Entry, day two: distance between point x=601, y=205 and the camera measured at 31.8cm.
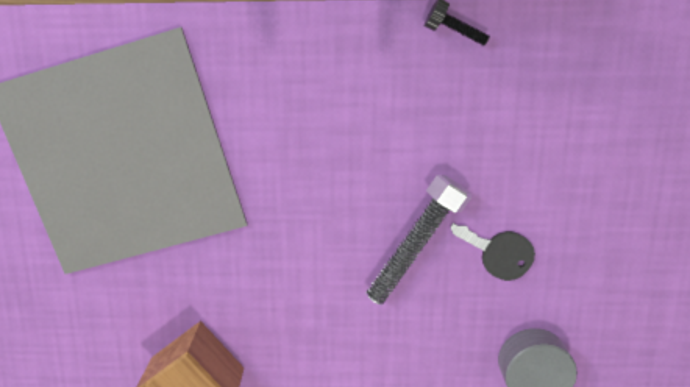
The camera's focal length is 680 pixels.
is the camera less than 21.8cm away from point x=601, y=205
nope
